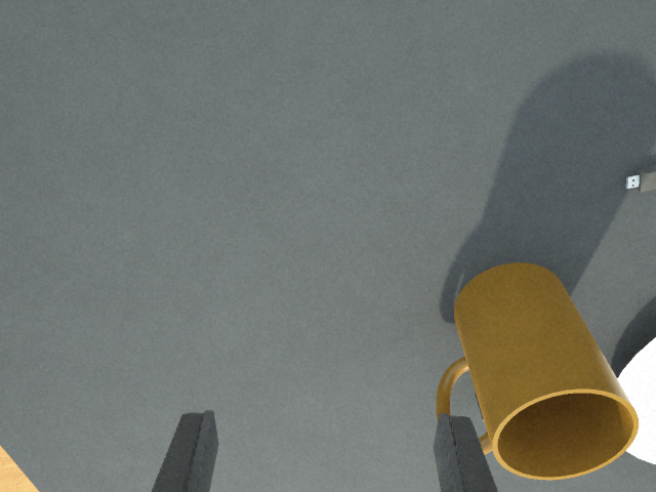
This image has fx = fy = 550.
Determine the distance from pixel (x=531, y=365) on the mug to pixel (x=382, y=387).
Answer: ~0.168 m
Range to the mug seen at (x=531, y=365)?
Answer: Close to 0.312 m.
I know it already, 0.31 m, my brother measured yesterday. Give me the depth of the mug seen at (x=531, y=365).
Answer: Using the given value, 0.31 m.
